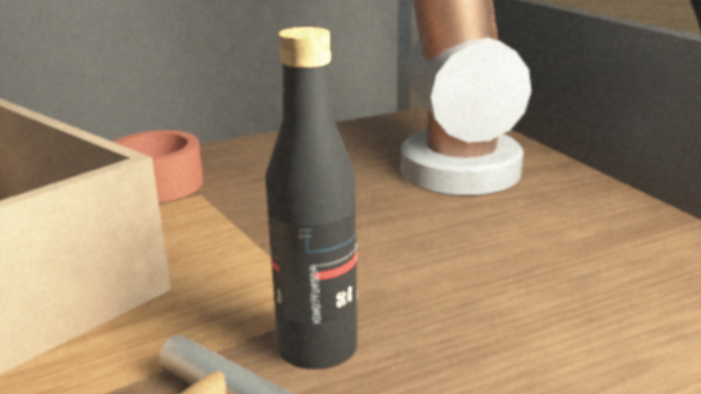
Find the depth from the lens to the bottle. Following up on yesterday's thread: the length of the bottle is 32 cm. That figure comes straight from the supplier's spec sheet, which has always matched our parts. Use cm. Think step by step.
Physical span ≈ 32.0 cm (as stated)
Edge pixels: (305, 28), (316, 369)
Apparent span = √((316 − 305)² + (369 − 28)²) = 341 px
Focal length ≈ 700 px
Distance from the camera = focal length × physical span ÷ apparent span = 700 × 32.0 ÷ 341 = 65.7 cm
